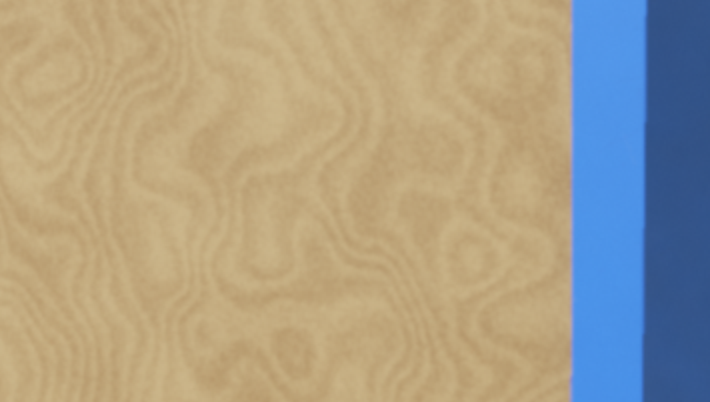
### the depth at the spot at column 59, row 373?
41 centimeters

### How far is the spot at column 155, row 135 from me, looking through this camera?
39.2 centimeters

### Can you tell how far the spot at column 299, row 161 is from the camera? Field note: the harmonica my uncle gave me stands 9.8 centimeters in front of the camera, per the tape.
37.9 centimeters

